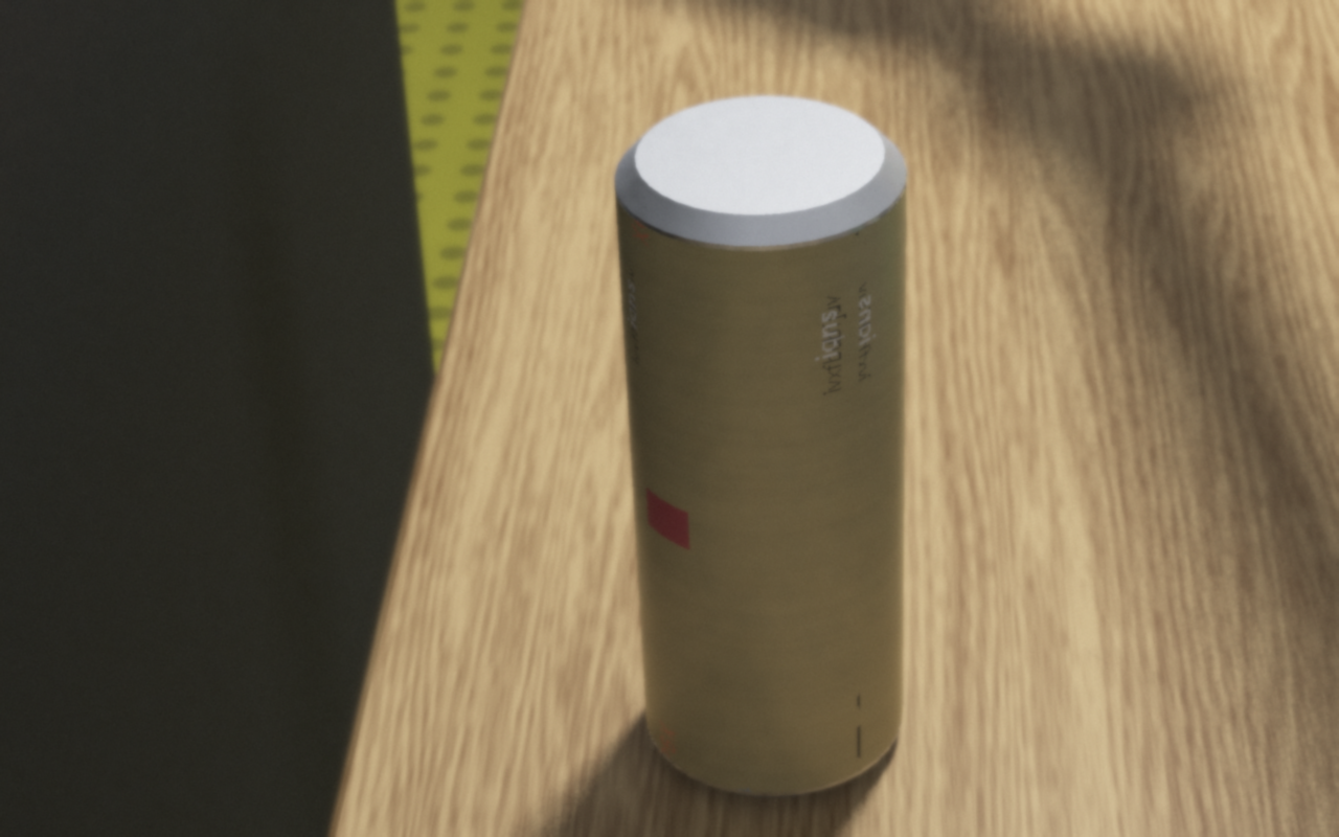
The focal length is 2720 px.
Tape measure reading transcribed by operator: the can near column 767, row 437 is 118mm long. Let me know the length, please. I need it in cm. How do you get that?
Real size ≈ 11.8 cm (from the question)
Answer: 11.8 cm
